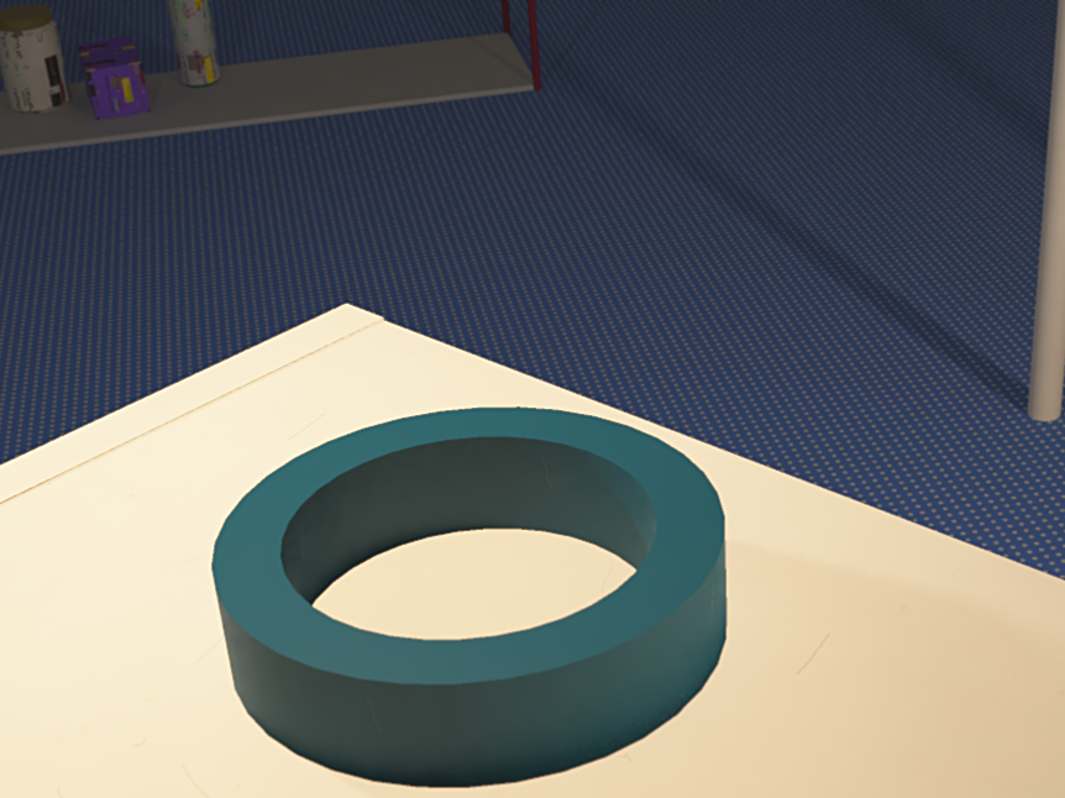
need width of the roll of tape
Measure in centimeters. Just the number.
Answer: 10
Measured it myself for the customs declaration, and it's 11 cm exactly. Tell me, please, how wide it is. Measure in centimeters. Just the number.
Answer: 11
